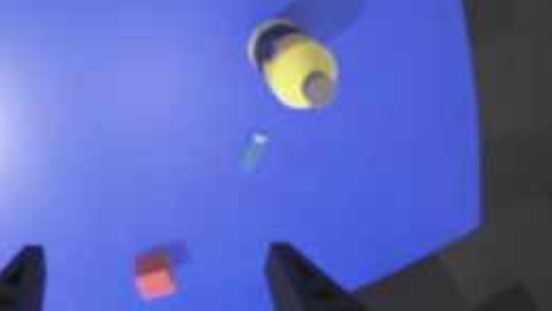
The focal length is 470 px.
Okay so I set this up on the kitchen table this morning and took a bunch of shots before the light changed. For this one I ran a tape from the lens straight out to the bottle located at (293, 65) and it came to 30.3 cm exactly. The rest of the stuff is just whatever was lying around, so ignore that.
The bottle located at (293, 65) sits 30.3 cm from the camera.
